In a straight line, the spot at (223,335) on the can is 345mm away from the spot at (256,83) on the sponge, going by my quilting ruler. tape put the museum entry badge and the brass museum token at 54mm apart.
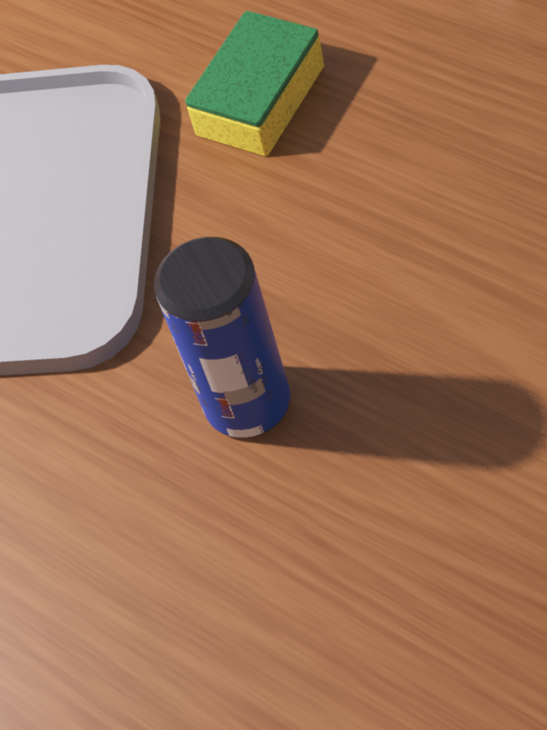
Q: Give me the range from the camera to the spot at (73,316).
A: It's 1149mm away.
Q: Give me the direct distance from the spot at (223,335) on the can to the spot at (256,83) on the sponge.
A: 345mm, going by the figure you gave.
